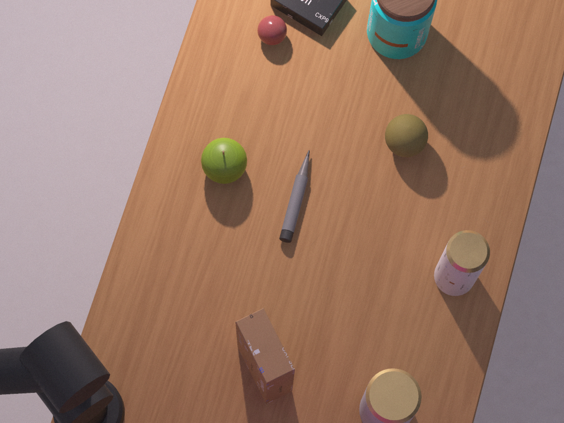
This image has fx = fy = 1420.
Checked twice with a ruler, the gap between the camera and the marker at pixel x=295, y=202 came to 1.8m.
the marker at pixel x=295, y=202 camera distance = 1.8m
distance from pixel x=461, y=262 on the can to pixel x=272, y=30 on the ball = 0.4m
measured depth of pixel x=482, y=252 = 1.7m
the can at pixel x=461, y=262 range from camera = 1.7m
